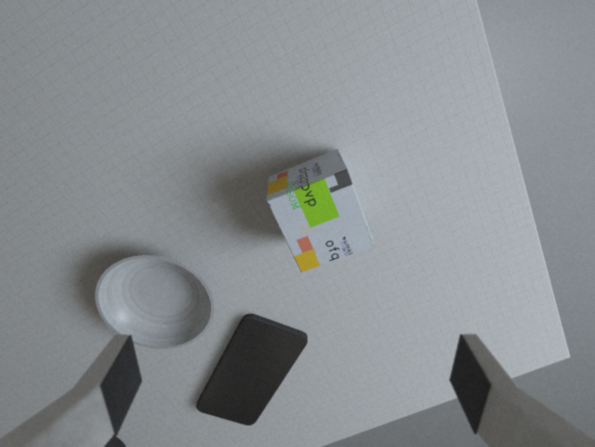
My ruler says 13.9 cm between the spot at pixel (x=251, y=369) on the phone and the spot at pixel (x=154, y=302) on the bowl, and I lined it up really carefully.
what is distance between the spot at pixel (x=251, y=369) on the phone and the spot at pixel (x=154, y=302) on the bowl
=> 13.9 cm.
